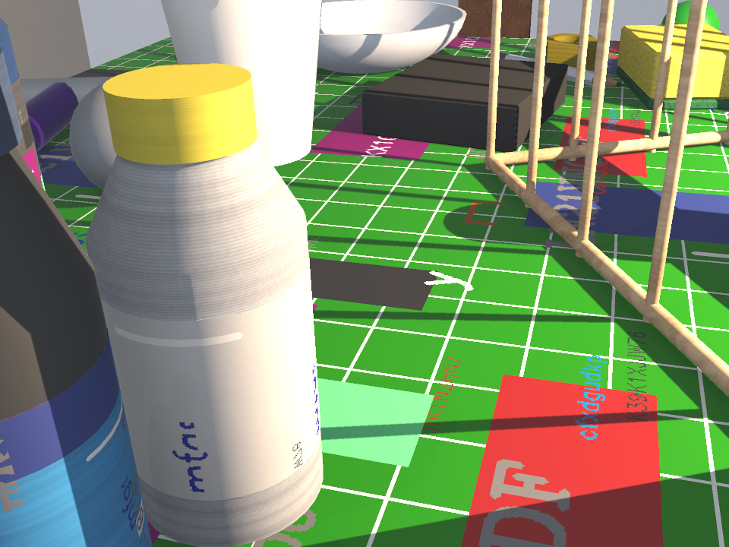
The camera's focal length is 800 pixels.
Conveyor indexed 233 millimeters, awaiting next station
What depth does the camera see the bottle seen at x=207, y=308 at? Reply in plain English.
It's 162 millimeters away.
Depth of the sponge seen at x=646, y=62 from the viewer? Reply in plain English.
Looks like 507 millimeters.
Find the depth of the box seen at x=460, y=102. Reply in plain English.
Depth: 440 millimeters.
